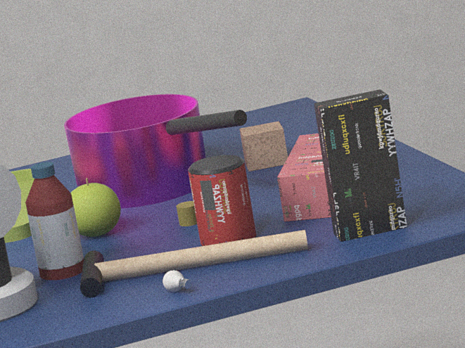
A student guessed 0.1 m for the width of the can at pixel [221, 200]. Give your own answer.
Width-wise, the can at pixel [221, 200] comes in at 0.07 m.
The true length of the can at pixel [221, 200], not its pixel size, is 0.11 m.
